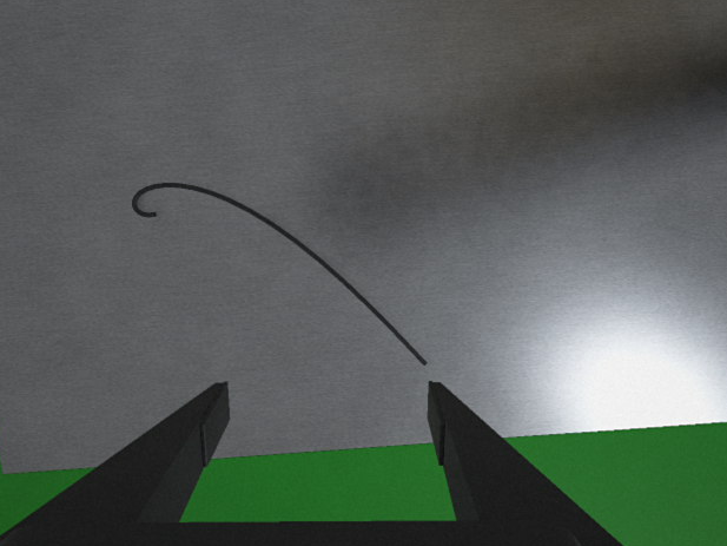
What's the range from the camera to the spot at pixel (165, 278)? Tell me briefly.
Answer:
45.2 centimeters or so.
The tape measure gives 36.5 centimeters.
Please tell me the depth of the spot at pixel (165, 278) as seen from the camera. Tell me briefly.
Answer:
36.5 centimeters, going by the figure you gave.
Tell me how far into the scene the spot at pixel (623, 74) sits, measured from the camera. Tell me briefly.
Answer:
34.1 centimeters.
